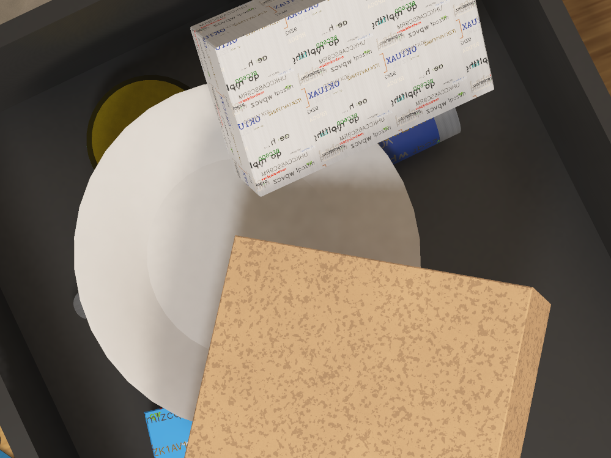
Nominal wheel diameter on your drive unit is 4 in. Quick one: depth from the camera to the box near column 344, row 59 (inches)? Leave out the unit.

42.3

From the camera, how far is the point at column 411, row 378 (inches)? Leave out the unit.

40

